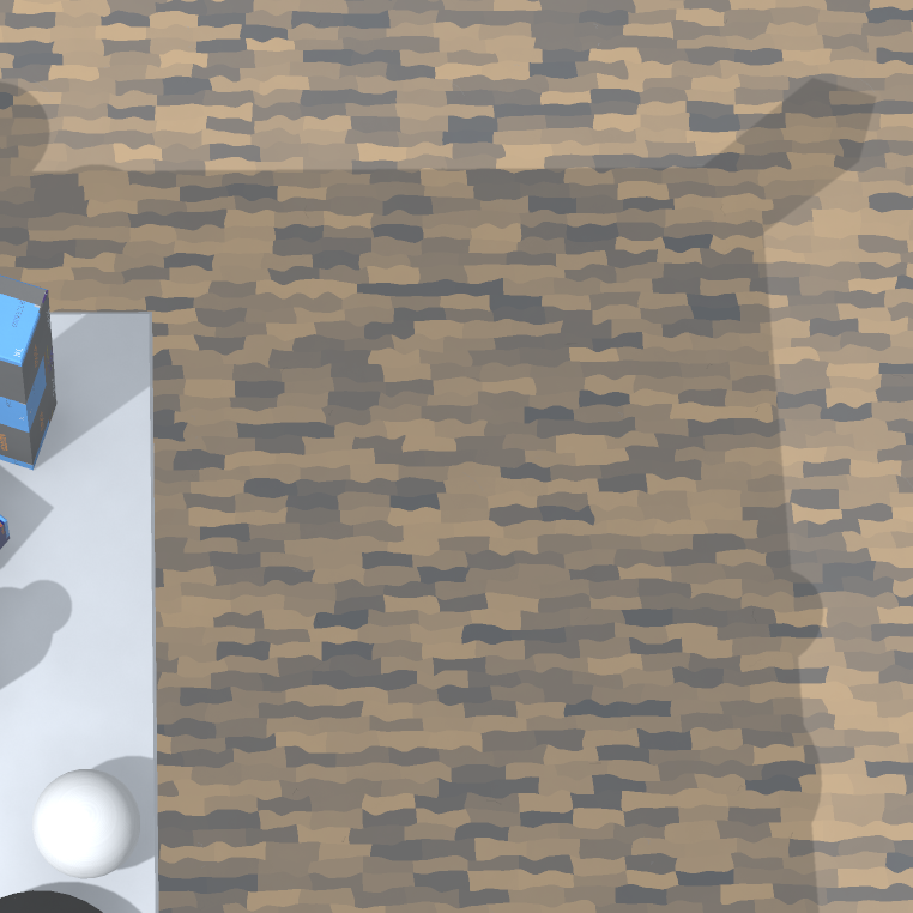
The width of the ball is 0.06 metres.
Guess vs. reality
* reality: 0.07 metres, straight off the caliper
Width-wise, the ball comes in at 0.07 metres.
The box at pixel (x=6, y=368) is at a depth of 1.74 metres.
